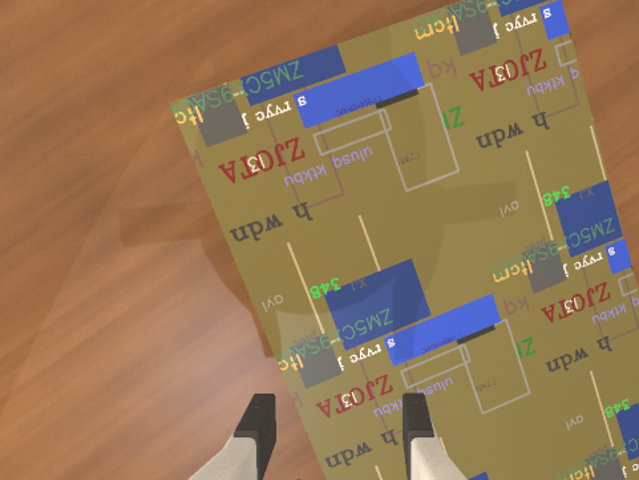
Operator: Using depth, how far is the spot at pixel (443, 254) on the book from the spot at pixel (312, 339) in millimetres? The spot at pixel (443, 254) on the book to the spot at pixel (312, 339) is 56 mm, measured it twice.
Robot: 56
